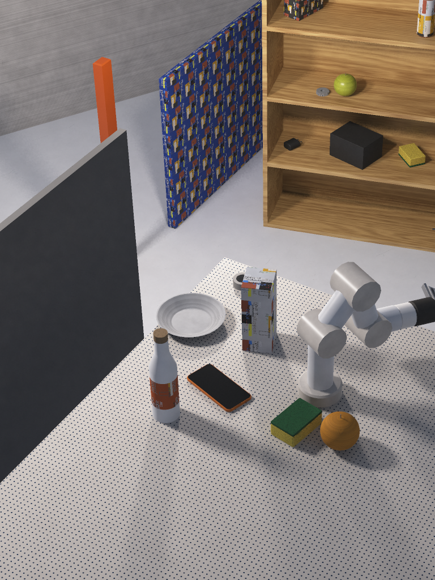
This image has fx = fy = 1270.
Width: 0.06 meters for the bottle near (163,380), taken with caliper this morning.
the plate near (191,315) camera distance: 3.1 meters
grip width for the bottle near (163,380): 0.06 meters
